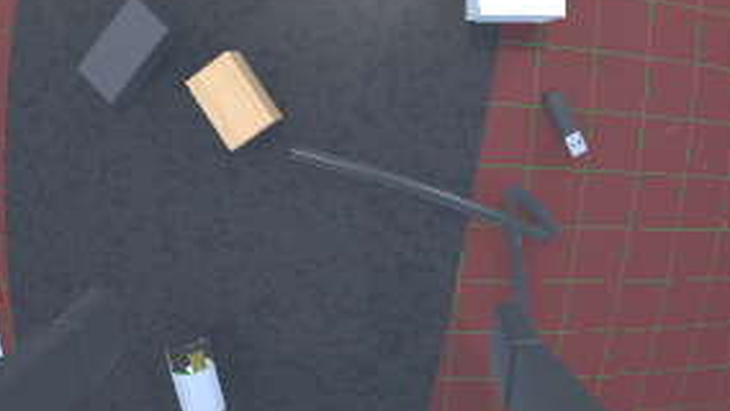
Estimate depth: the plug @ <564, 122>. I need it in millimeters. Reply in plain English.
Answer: The distance from the camera to the plug @ <564, 122> is 265 mm.
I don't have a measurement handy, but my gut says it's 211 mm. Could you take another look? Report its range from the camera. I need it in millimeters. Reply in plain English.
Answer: The plug @ <564, 122> is at a depth of 265 mm.
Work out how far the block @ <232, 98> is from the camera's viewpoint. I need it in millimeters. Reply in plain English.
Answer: The camera is separated from the block @ <232, 98> by 256 mm.
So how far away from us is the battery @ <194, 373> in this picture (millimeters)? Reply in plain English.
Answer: The camera depth at the battery @ <194, 373> is 292 mm.
